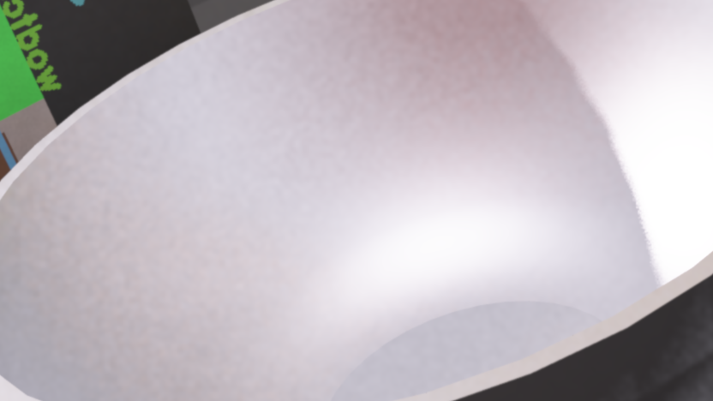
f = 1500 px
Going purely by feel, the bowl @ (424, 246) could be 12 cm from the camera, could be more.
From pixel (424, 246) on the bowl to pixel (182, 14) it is 9.6 cm.
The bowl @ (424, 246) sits 28.3 cm from the camera.
